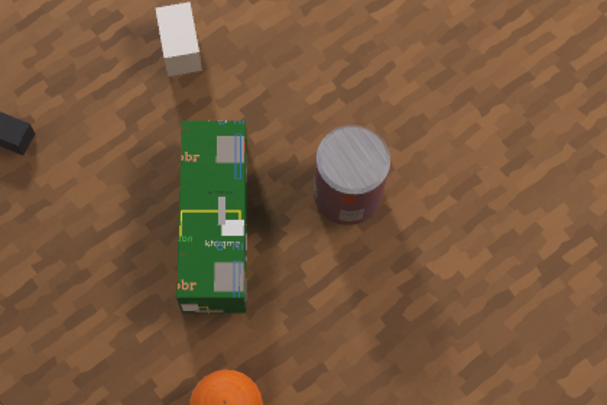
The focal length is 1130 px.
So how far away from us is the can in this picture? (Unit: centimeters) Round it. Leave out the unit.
111

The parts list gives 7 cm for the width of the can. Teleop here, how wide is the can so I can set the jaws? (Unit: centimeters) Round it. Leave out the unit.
7

